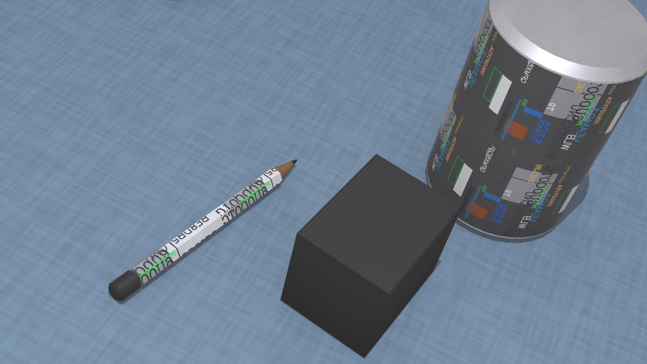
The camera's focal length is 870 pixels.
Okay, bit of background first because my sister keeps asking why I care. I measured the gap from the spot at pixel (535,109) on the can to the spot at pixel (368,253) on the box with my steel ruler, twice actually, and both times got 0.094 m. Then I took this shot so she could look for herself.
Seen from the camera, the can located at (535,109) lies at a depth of 0.362 m.
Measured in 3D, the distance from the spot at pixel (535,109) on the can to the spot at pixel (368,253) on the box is 0.094 m.
